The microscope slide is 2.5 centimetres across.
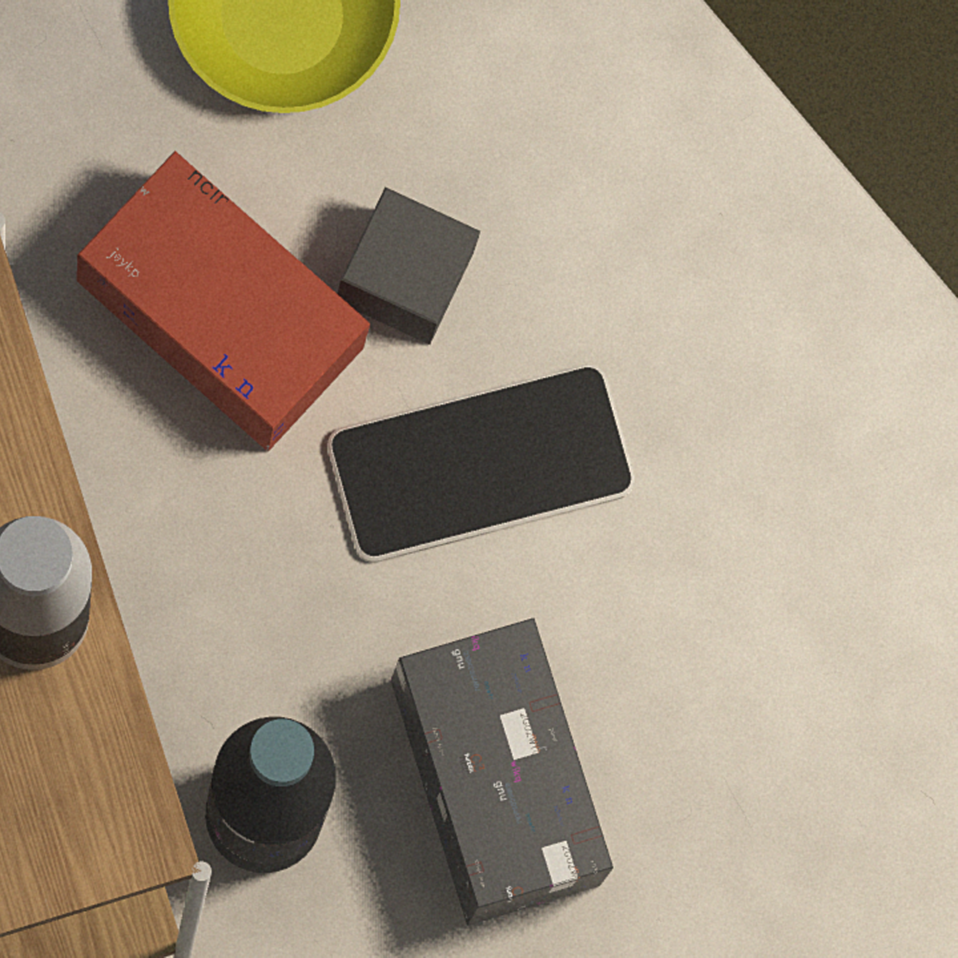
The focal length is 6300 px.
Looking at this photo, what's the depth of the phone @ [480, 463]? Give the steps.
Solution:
Real size ≈ 7.2 cm
Endpoints: (463, 395), (498, 530)
Size in the image = √((498 − 463)² + (530 − 395)²) = 139 px
Depth = focal length × real size / size in the image = 6300 × 7.2 / 139 = 326.3 cm
